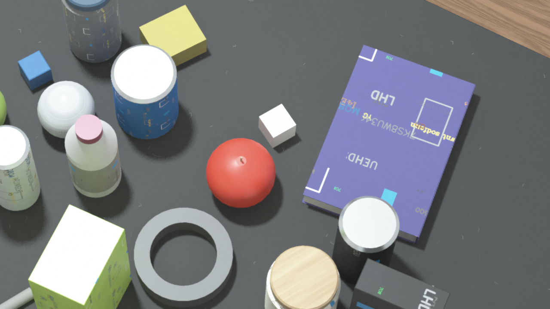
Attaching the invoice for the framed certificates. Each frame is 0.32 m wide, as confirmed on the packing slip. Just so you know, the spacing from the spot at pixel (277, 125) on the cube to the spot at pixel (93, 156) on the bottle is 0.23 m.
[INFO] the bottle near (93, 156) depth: 1.91 m
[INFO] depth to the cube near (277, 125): 2.01 m
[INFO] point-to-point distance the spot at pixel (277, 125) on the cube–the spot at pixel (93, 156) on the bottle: 0.23 m
